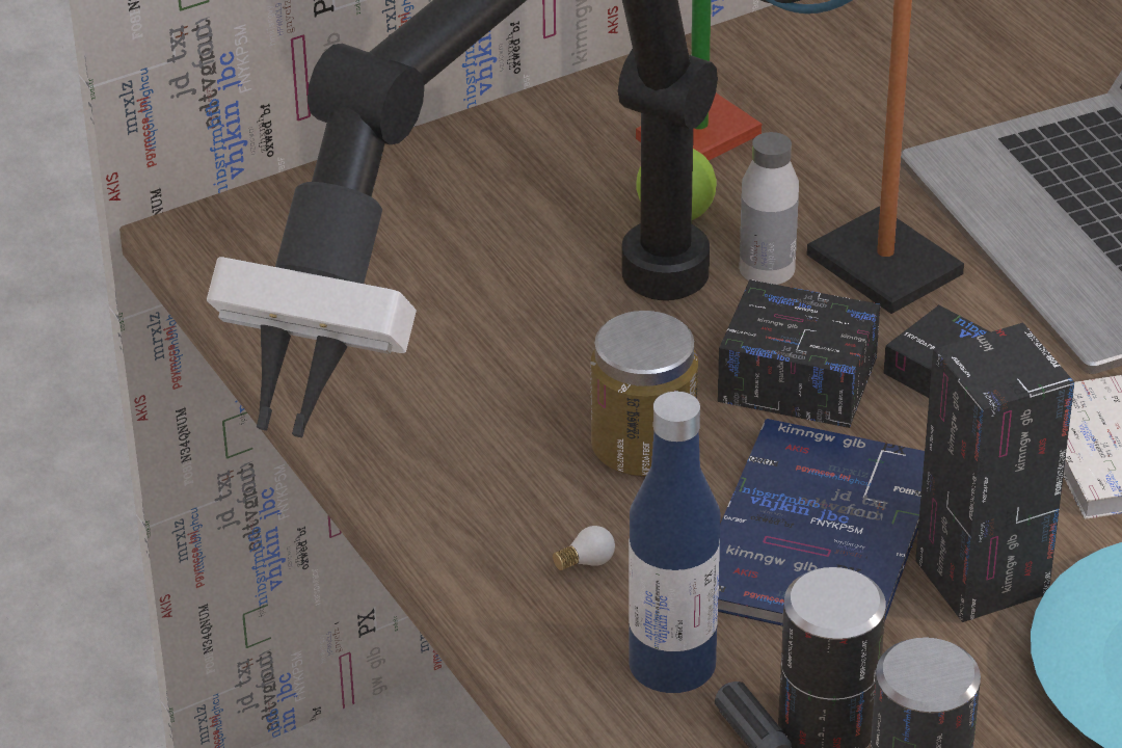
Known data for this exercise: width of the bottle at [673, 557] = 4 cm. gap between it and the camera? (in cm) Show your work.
Actual size = 4.0 cm (as stated)
Edge pixels: (629, 541), (718, 542)
Size in the image = sqrt((718 - 629)**2 + (542 - 541)**2) = 89 px
Focal length ~ 3180 px
Distance from the camera = focal length * actual size / size in the image = 3180 * 4.0 / 89 = 142.9 cm
